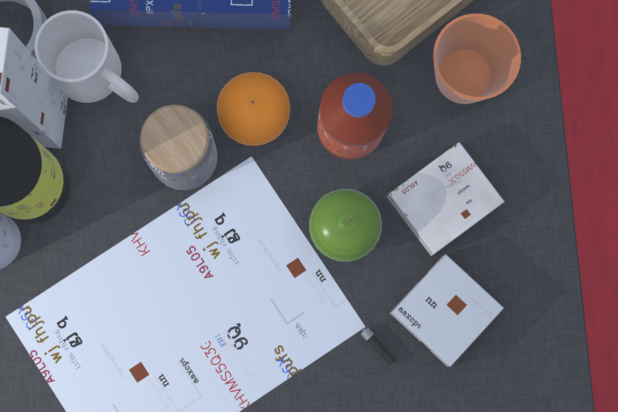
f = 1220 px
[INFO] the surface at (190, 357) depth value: 1226 mm.
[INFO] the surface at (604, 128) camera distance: 1724 mm.
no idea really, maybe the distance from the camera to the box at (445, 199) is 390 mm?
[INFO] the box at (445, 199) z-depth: 1224 mm.
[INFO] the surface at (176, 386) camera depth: 1222 mm.
